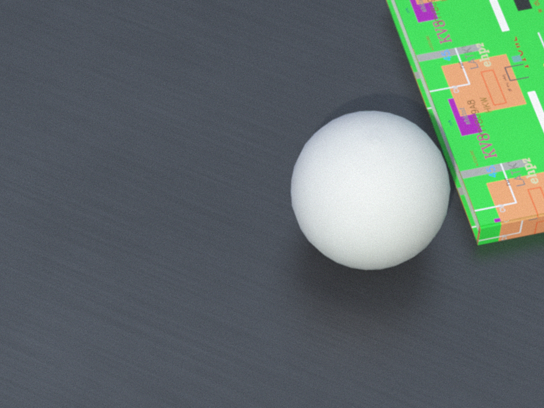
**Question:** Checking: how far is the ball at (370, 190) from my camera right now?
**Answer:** About 0.855 m.

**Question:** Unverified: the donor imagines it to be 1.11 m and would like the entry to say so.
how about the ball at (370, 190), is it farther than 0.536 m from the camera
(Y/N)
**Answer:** Y.

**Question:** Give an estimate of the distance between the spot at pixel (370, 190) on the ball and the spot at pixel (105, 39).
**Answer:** About 0.183 m.

